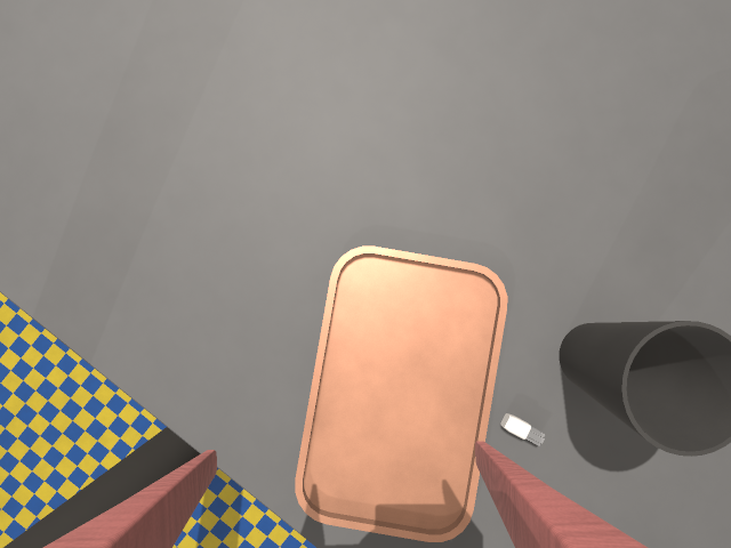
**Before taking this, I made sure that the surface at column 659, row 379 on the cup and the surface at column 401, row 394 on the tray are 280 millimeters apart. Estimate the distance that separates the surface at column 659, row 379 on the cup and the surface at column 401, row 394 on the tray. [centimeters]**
28 cm

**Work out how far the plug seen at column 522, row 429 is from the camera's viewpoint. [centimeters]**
roughly 46.5 cm

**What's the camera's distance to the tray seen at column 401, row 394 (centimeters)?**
roughly 47.7 cm

